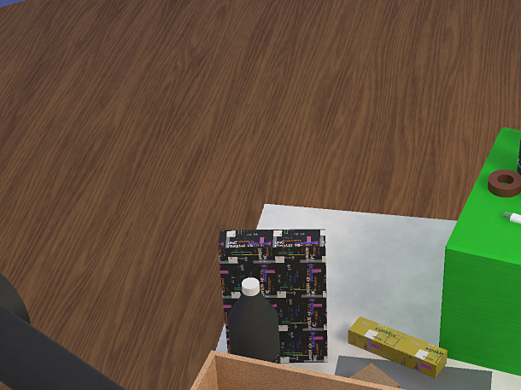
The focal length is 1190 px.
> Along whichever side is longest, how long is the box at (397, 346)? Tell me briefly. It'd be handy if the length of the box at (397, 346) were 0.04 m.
Probably 0.2 m.
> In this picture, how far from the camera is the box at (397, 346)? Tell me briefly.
Estimated at 2.3 m.
